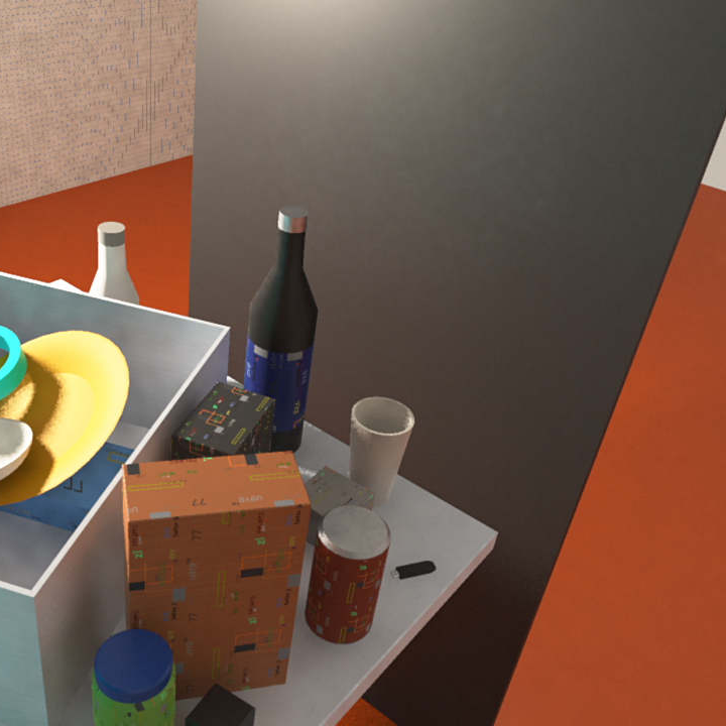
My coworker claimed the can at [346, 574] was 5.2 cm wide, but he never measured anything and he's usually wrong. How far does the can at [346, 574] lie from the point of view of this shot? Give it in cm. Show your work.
Real size: about 6.3 cm
Edges: (311, 569), (381, 580)
Apparent size = sqrt((381 - 311)^2 + (580 - 569)^2) = 71 px
Focal length: about 840 px
Depth = focal length * real size / apparent size = 840 * 6.3 / 71 = 74.5 cm
